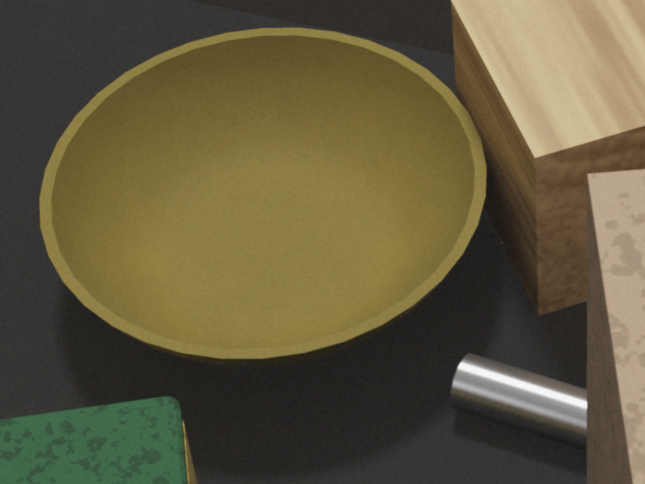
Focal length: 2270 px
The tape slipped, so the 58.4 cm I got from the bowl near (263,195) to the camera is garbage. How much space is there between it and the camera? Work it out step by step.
Actual size ≈ 11.3 cm
Endpoints: (39, 197), (484, 197)
Size in the image = 484 - 39 = 445 px
Depth = focal length · actual size / size in the image = 2270 · 11.3 / 445 = 57.6 cm
